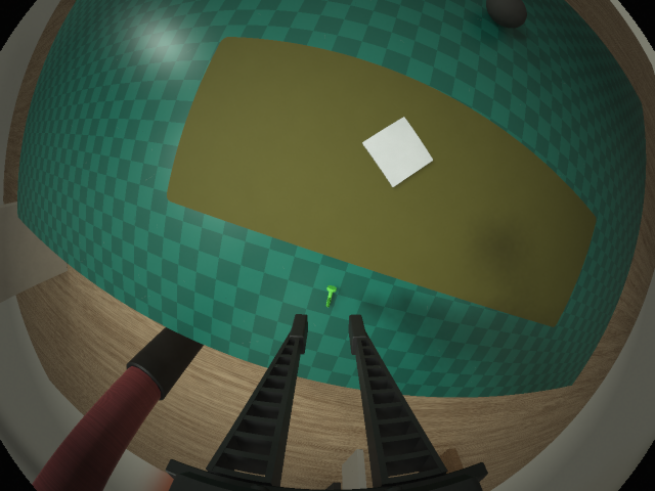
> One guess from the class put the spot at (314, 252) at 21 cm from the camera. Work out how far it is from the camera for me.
About 23.2 cm
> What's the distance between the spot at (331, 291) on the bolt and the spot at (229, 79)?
About 24.7 cm
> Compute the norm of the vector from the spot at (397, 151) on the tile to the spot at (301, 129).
About 9.3 cm
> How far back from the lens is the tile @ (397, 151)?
About 20.5 cm
